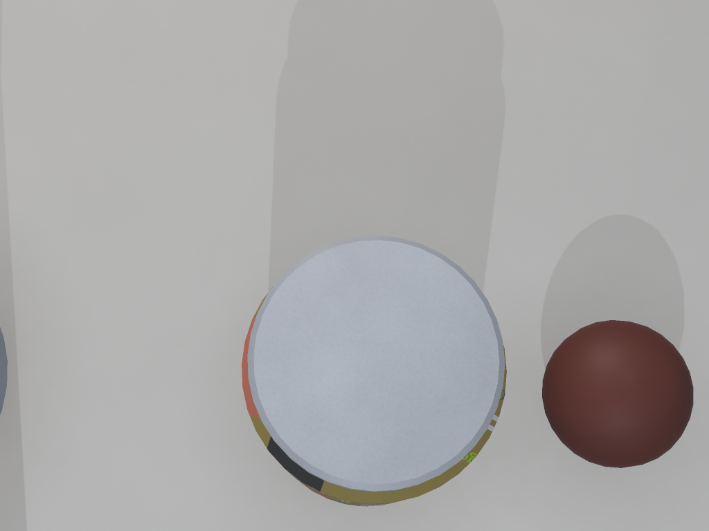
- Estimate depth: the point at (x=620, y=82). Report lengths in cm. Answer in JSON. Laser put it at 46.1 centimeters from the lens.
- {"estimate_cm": 46.1}
